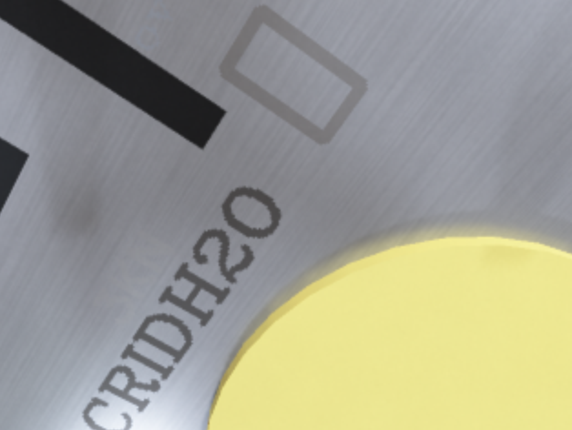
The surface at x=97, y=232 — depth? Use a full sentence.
The surface at x=97, y=232 sits 11 cm from the camera.
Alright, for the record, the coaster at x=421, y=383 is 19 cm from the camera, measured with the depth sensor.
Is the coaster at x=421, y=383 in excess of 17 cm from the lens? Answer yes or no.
Yes
